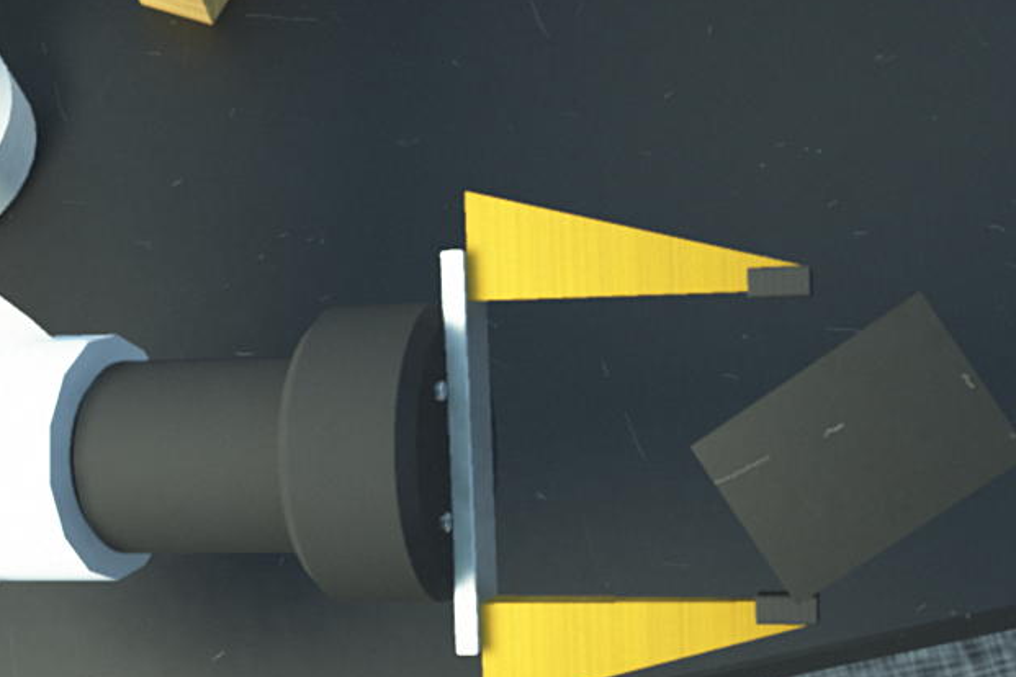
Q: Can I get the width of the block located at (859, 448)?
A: Maybe 0.047 m.
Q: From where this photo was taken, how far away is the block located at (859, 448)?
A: It's 0.36 m away.
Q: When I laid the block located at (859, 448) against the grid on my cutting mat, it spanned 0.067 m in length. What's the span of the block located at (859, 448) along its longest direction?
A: 0.067 m.
